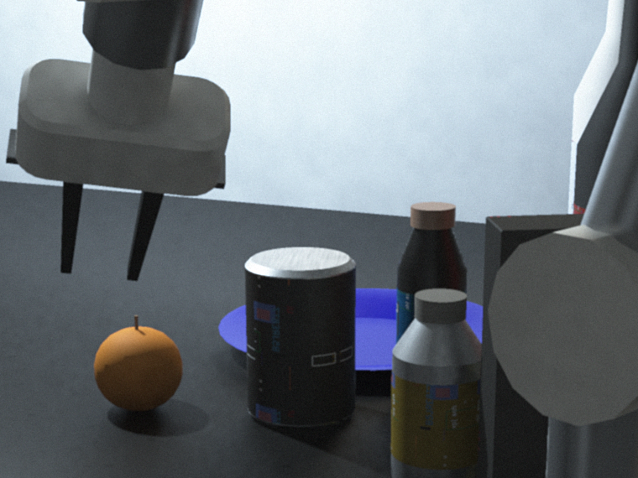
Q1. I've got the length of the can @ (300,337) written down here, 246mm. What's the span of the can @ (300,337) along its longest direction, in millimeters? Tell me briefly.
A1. 246 mm.

